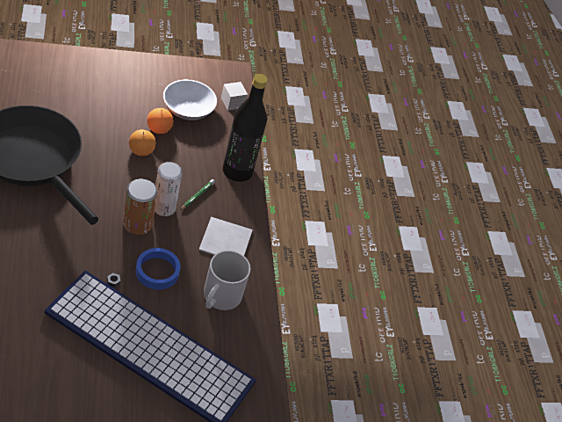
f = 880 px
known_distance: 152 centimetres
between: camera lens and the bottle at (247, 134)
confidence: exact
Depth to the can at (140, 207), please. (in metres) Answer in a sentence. The camera is 1.43 metres from the can at (140, 207).
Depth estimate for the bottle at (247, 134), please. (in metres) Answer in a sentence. The answer is 1.52 metres.
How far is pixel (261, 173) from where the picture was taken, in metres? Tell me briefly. 1.64 metres.
